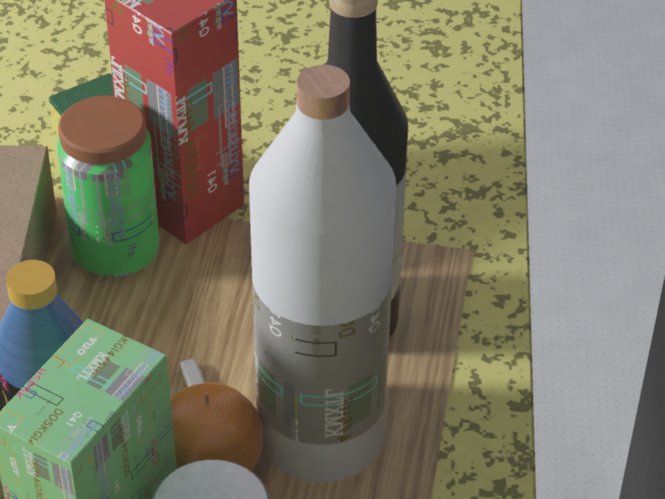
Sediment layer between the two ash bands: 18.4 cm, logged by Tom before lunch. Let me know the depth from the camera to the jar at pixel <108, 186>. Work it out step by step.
Real size ≈ 6.7 cm
Edge pixels: (62, 190), (154, 182)
Size in pixels = √((154 − 62)² + (190 − 182)²) = 92 px
Focal length ≈ 1730 px
Depth = focal length × real size ÷ size in pixels = 1730 × 6.7 ÷ 92 = 126.0 cm
